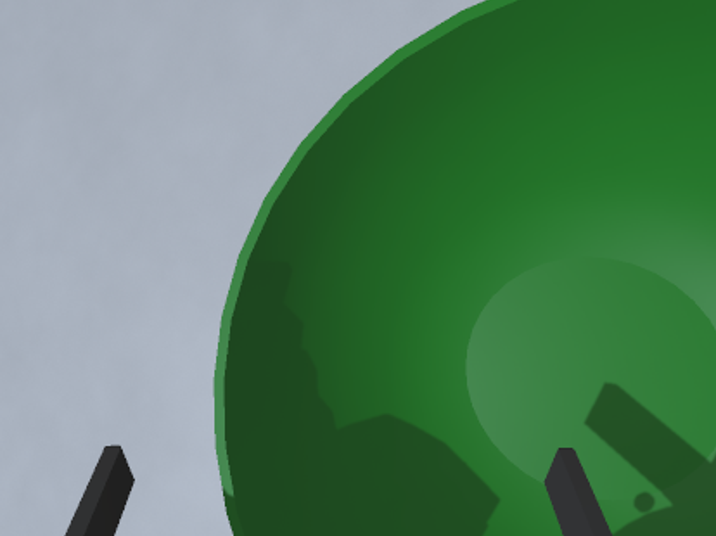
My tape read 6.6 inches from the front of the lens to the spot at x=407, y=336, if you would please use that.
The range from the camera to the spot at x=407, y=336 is 6.6 inches.
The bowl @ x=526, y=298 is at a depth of 6.5 inches.
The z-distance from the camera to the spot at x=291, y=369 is 5.6 inches.
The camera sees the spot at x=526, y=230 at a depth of 6.4 inches.
